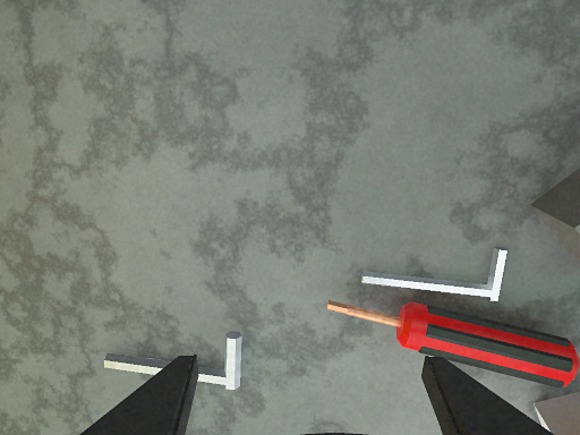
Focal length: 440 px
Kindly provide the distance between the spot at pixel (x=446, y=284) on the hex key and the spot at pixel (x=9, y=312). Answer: 24.5 centimeters.
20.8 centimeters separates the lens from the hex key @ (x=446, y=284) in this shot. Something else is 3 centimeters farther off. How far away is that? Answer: 23.8 centimeters.
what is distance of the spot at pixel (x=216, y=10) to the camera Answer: 20.1 centimeters.
